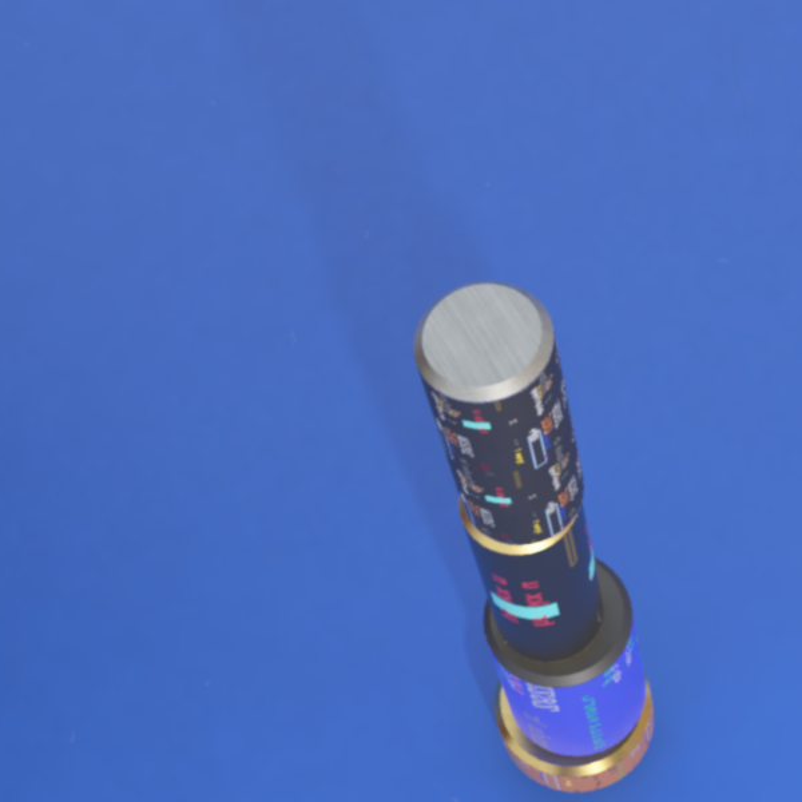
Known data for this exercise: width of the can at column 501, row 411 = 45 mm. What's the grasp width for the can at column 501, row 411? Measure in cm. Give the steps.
Actual size = 4.5 cm (given)
So the width is 4.5 cm.
